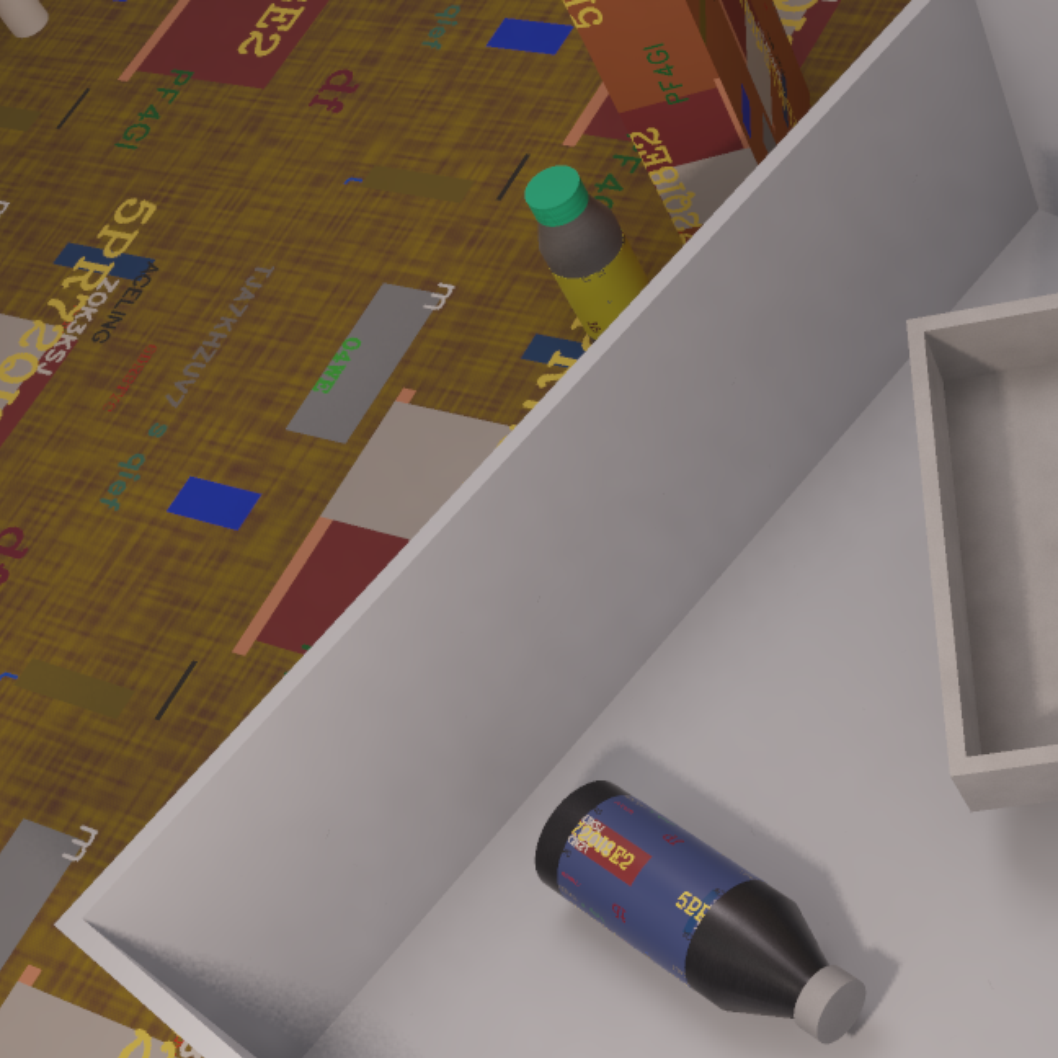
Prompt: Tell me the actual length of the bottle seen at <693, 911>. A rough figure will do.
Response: Around 17 cm.

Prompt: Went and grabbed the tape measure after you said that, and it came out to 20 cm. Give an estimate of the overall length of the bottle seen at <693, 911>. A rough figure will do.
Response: 20 cm.

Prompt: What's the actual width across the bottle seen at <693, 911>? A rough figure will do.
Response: Around 6 cm.

